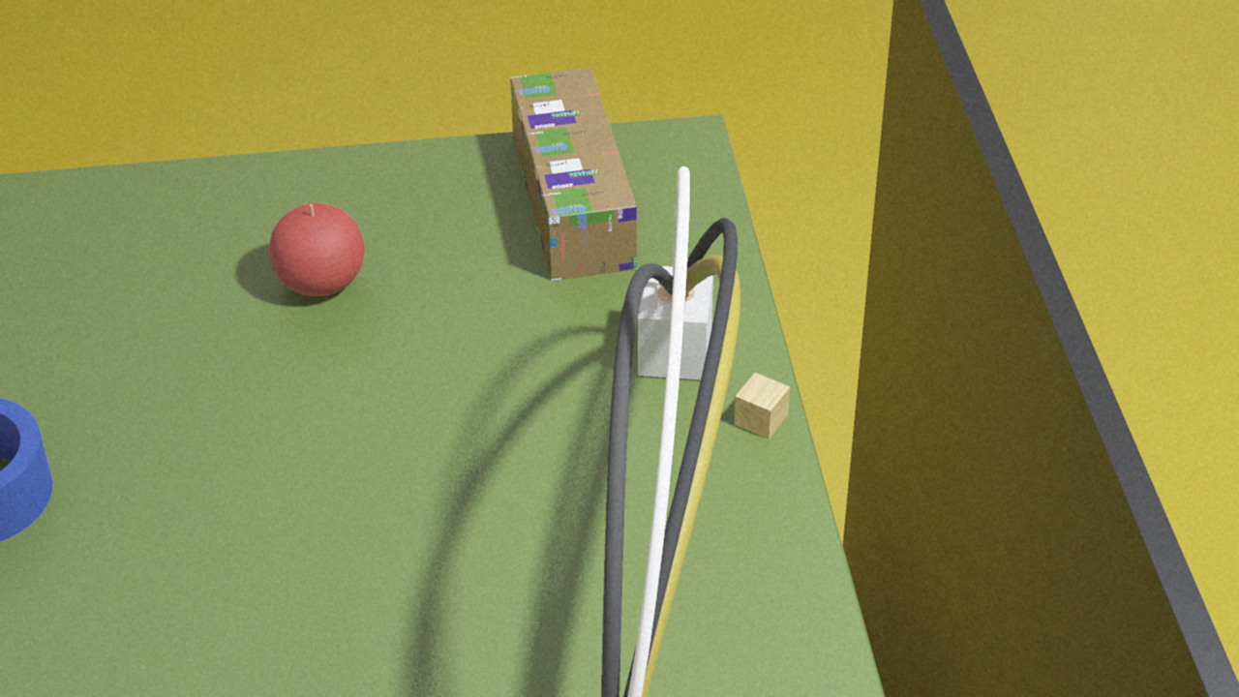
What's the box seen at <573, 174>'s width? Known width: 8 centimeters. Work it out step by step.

Real size: about 8.0 cm, as given
There's nothing to calculate: the width is 8.0 cm.
